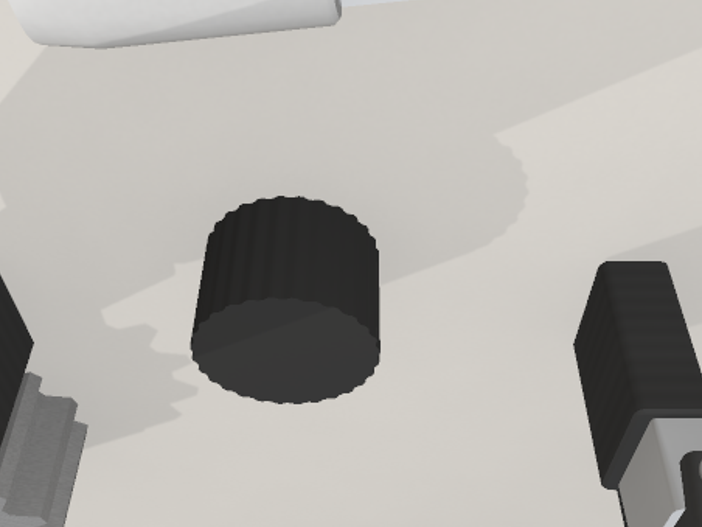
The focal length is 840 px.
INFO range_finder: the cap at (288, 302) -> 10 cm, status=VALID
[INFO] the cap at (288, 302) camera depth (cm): 10
